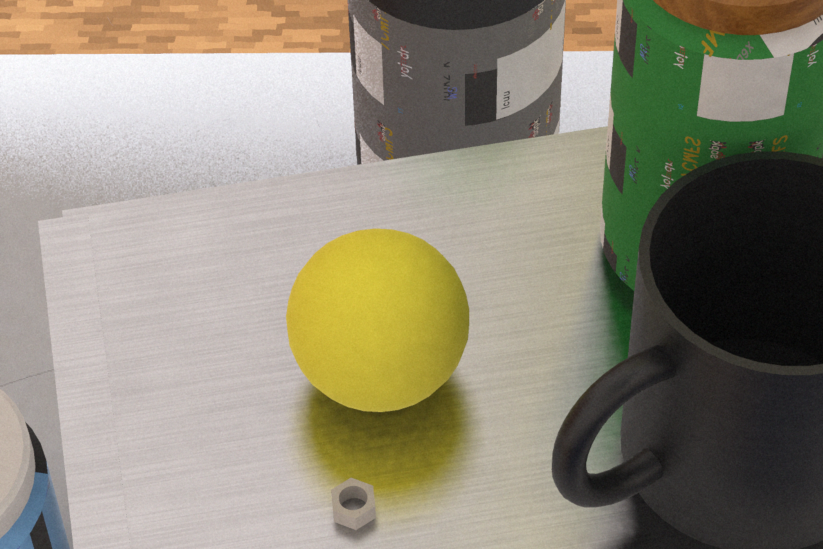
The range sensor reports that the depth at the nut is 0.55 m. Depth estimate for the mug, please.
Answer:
The depth is 0.499 m.
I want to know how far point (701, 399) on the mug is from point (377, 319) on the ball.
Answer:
I get 0.084 m.
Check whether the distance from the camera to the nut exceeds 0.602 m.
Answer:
No
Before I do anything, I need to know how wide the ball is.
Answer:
0.046 m wide.
